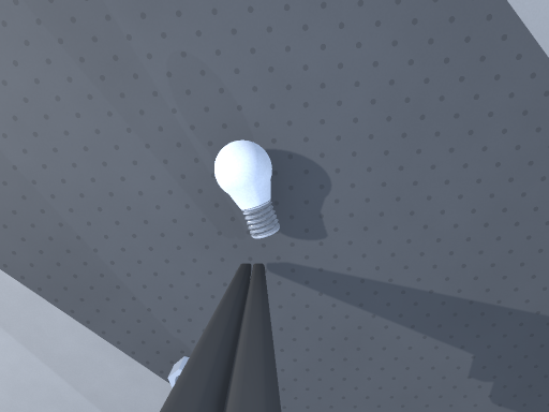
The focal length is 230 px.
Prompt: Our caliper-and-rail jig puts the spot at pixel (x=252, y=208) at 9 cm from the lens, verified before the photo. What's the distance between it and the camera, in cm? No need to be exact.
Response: 9 cm

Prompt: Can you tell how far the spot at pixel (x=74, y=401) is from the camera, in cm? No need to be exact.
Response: approx. 14 cm

